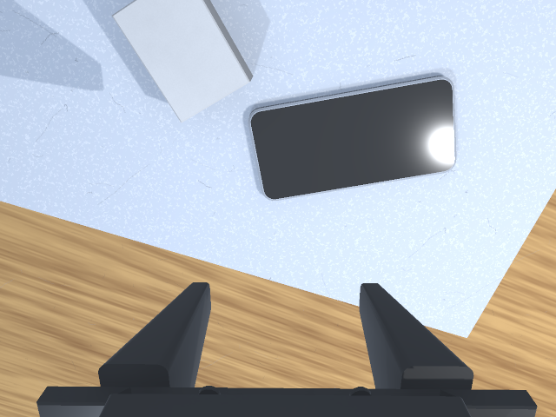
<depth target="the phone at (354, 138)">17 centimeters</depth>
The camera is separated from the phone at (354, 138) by 17 centimeters.
